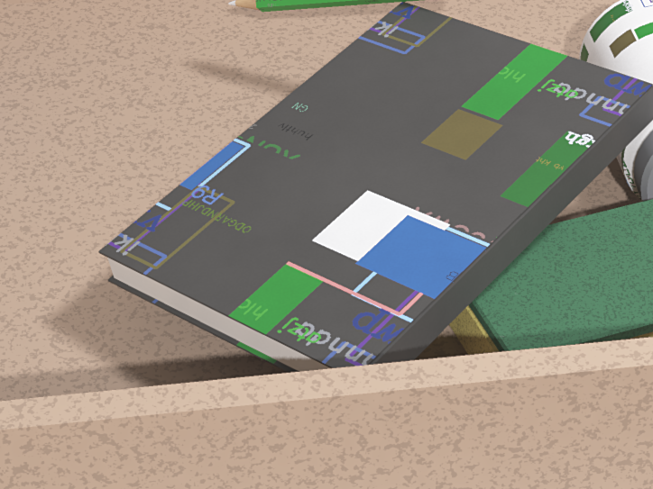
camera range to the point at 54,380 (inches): 26
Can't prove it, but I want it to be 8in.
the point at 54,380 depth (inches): 26
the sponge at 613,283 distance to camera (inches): 25
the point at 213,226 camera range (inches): 26
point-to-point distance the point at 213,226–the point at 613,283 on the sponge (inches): 6
